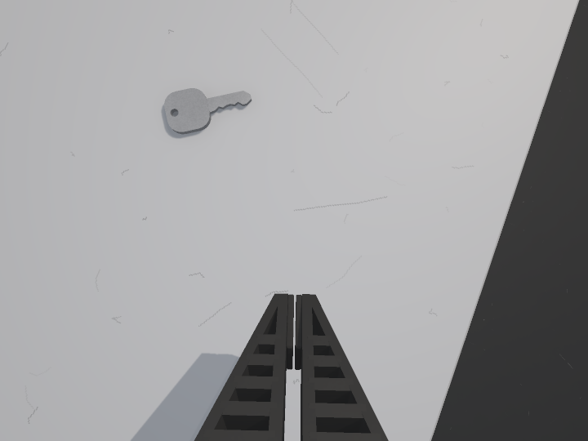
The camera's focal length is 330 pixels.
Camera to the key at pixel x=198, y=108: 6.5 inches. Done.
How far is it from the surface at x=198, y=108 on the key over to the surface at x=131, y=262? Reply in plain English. 3.2 inches
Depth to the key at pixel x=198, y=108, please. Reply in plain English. You said it's 6.5 inches.
